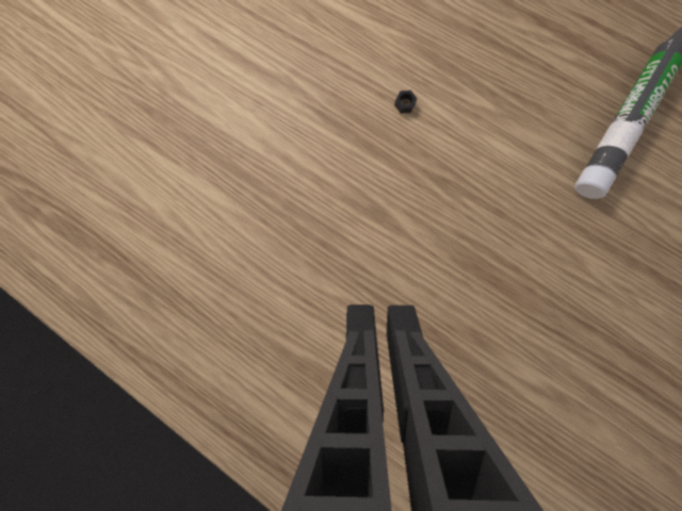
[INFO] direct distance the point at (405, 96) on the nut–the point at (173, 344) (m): 0.228
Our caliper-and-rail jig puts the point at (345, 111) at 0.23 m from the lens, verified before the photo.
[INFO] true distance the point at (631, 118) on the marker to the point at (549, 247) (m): 0.09
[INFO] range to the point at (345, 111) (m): 0.23
